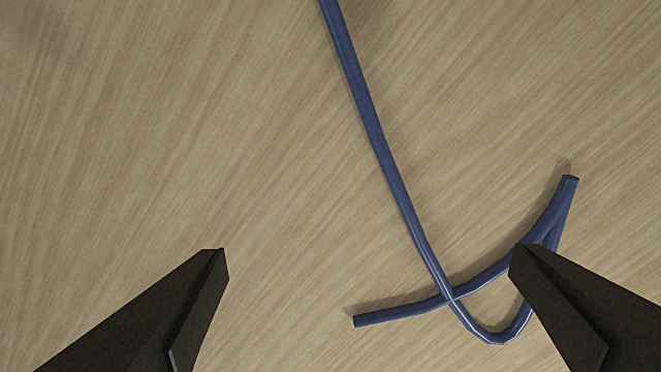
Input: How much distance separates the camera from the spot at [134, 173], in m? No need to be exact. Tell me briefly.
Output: About 0.14 m from the camera.
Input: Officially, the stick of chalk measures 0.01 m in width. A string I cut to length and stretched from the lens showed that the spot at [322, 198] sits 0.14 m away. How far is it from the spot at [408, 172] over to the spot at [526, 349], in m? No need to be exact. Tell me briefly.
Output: Straight line: 0.13 m.
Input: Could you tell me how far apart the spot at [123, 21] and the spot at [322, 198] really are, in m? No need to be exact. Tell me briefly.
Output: Straight line: 0.09 m.
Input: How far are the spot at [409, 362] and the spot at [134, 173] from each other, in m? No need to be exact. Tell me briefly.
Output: 0.17 m
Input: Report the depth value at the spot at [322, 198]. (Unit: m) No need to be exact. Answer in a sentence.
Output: That's 0.14 m.
